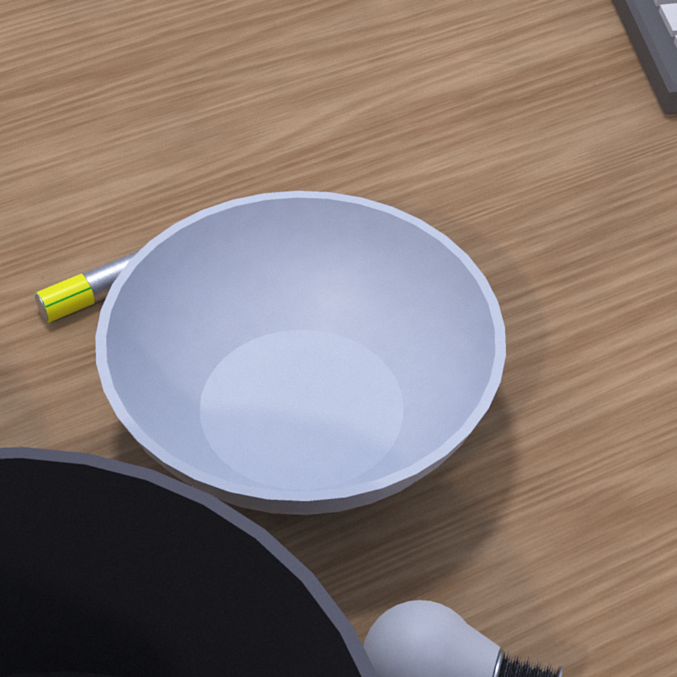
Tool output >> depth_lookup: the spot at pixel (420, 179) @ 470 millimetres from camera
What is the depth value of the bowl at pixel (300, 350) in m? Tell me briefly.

0.418 meters.

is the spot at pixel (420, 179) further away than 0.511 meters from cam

No

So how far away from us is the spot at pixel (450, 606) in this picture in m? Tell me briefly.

Depth: 0.369 meters.

